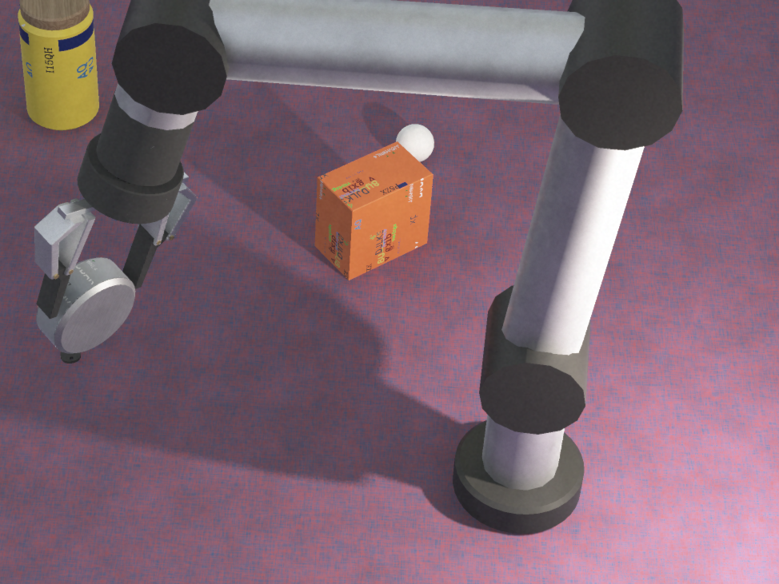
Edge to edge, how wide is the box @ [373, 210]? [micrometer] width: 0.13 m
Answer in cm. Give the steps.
Real size = 13.0 cm, as given
Answer: 13.0 cm
